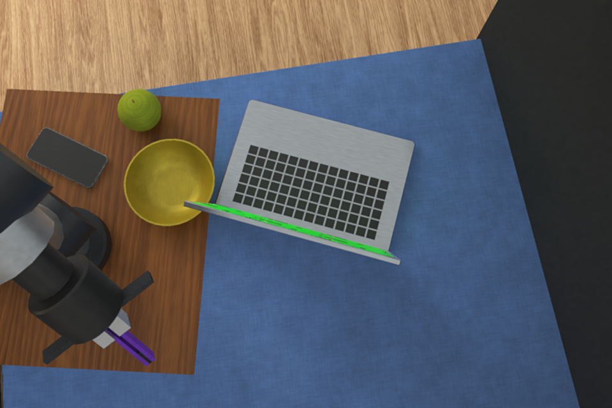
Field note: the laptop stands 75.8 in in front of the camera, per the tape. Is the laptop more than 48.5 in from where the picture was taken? Yep
